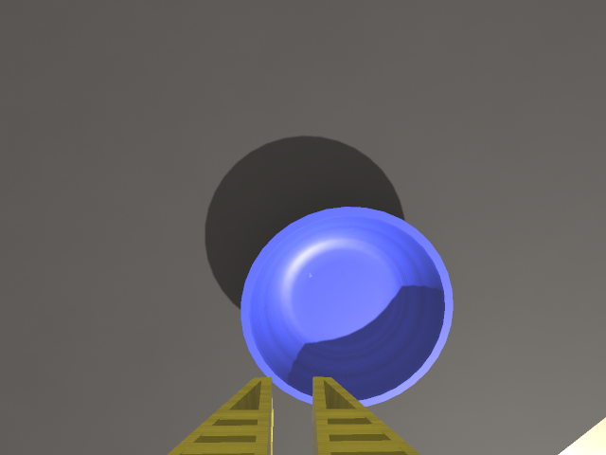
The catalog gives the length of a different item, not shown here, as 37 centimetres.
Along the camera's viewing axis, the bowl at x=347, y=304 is 18.6 centimetres out.
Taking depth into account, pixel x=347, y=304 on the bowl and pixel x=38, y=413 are 13.4 centimetres apart.
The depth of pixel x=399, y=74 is 17.4 centimetres.
